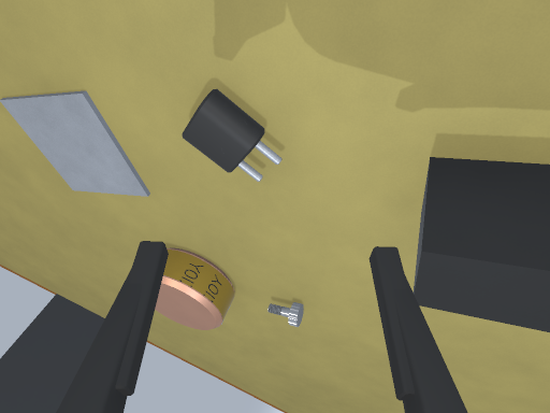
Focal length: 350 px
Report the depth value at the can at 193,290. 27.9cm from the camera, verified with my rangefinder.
27.9cm.
